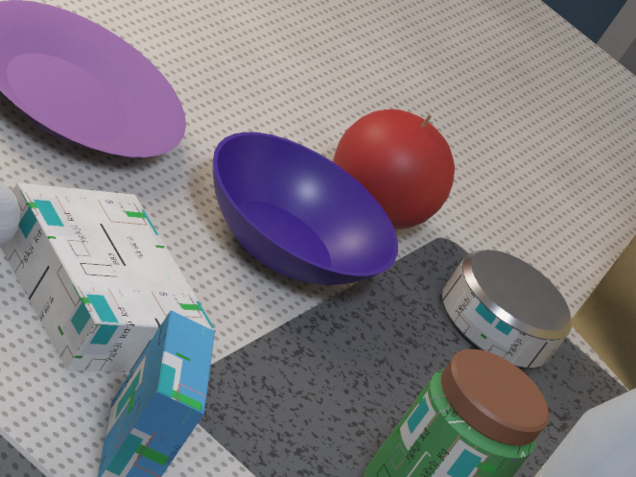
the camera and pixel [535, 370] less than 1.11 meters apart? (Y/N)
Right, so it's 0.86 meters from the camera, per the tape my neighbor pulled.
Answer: Y
